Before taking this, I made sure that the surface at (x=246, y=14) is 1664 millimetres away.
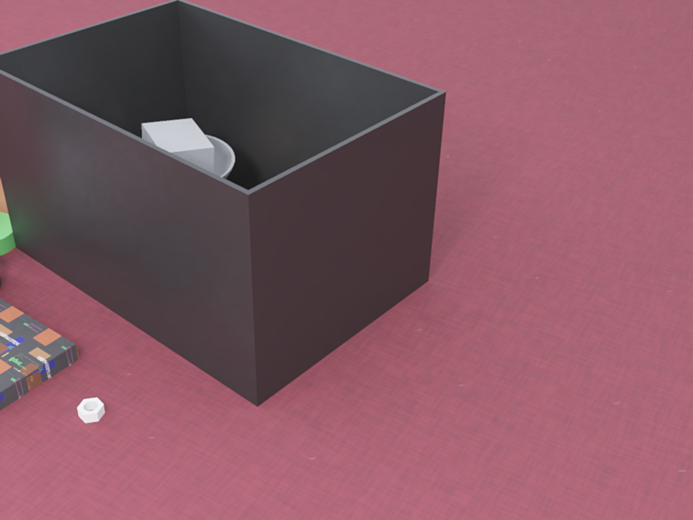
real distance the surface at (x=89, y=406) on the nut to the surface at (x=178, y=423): 83 millimetres
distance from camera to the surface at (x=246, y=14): 1664 millimetres
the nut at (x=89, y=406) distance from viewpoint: 808 millimetres
